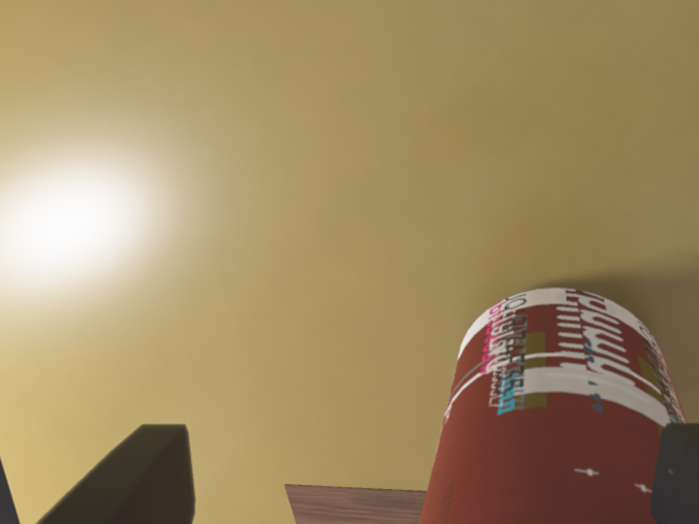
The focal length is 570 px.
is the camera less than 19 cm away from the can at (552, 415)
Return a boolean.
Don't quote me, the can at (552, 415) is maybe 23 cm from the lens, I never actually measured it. true
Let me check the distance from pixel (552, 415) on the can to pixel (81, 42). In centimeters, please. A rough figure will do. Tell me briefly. Close to 20 cm.
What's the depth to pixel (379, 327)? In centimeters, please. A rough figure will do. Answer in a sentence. The camera is 21 cm from pixel (379, 327).
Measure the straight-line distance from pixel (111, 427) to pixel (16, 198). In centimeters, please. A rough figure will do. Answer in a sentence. My estimate is 12 cm.
